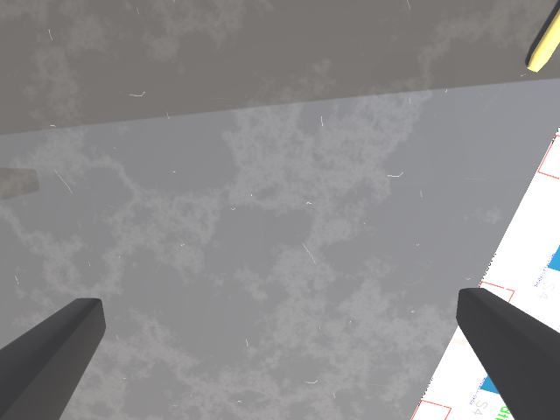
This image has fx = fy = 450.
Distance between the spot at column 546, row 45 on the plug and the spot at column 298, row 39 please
about 13.1 centimeters

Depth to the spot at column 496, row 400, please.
about 120.5 centimeters

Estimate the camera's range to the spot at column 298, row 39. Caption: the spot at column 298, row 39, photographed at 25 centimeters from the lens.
25 centimeters

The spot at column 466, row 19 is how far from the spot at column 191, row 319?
about 24.7 centimeters

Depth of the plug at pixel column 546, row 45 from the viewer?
about 24.1 centimeters

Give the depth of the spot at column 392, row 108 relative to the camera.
about 26.1 centimeters

